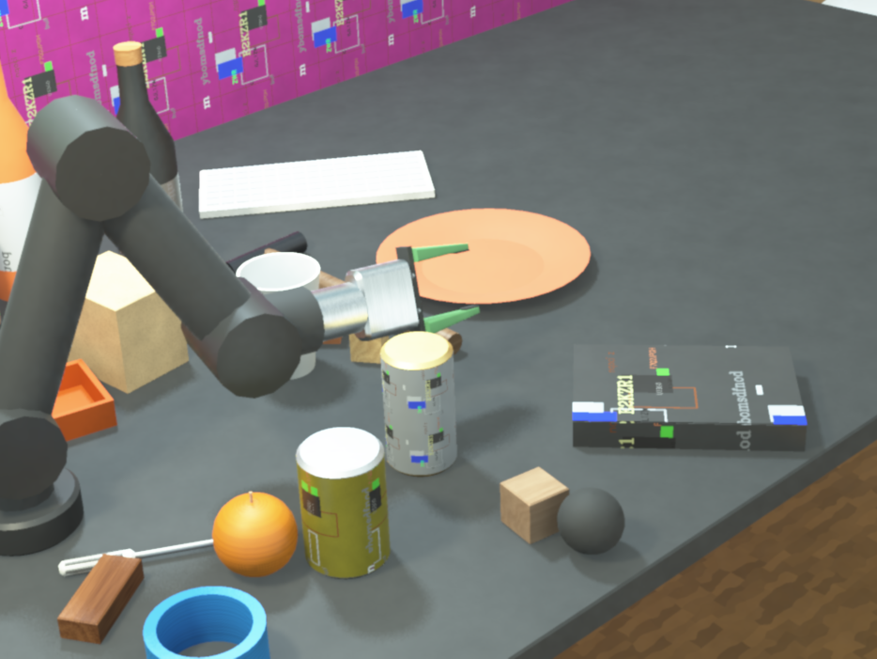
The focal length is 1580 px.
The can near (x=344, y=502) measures 0.07 m across.
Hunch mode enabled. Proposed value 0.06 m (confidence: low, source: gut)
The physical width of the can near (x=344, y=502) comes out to 0.07 m.
